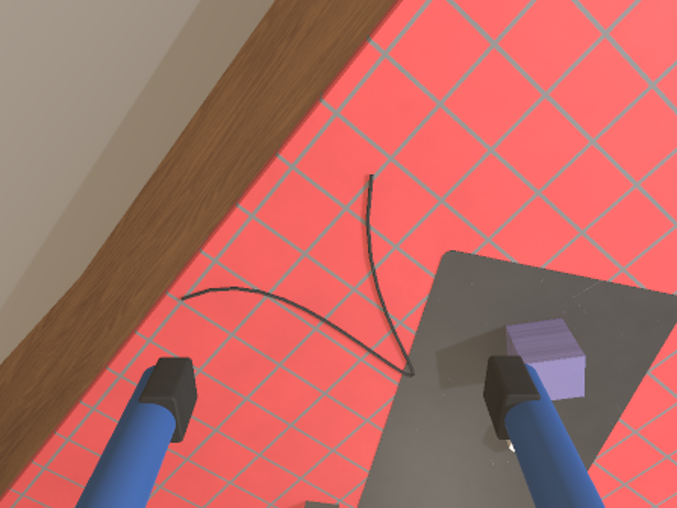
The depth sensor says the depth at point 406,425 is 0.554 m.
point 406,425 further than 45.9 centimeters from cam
Yep.
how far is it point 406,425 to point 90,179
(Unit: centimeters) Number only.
49
